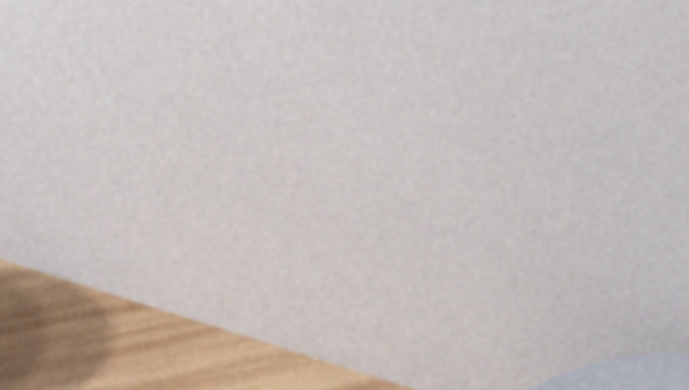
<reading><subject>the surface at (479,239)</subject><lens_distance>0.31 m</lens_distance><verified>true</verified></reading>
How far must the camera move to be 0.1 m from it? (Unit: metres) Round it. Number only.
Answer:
0.21
